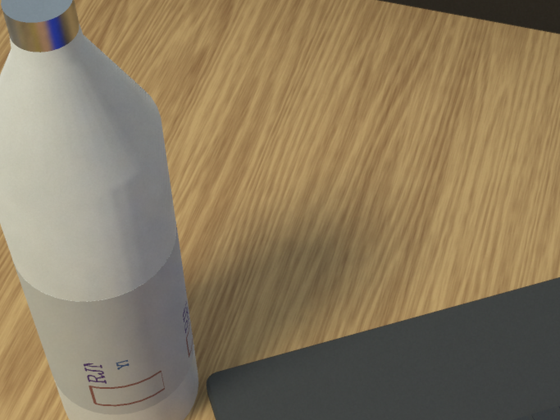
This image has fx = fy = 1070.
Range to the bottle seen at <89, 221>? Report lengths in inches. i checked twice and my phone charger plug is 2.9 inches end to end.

19.7 inches from the camera.

